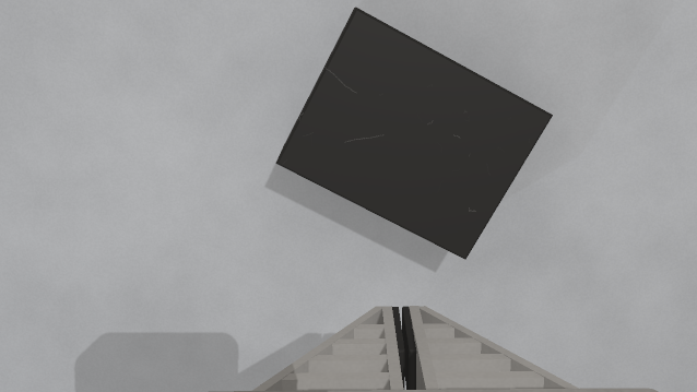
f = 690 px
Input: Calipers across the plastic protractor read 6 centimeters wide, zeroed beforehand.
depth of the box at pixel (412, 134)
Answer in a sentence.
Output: The distance between the lens and the box at pixel (412, 134) is 22.1 centimeters.
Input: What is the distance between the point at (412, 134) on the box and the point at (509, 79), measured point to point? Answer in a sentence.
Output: The straight-line distance between the point at (412, 134) on the box and the point at (509, 79) is 5.2 centimeters.
